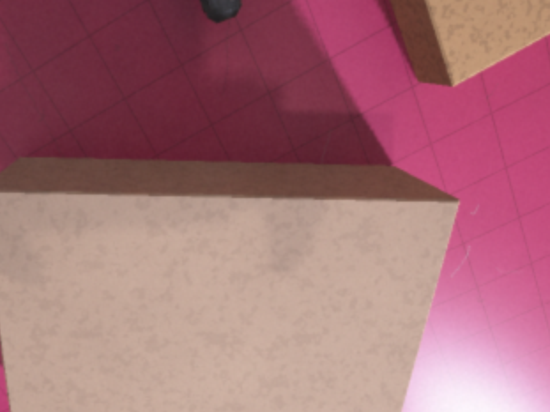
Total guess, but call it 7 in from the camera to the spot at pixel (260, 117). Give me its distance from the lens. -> 8.5 in
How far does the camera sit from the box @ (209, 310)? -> 7 in
